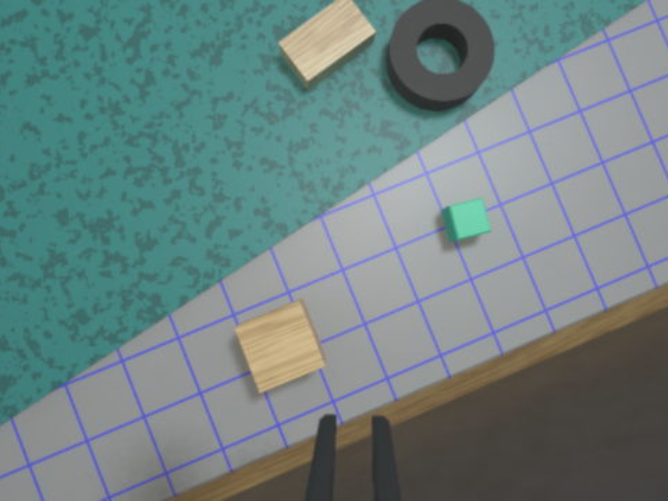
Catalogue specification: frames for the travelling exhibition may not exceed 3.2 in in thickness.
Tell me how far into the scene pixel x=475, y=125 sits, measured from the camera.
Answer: about 12.6 in
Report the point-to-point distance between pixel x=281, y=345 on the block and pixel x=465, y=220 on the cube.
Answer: about 5.2 in
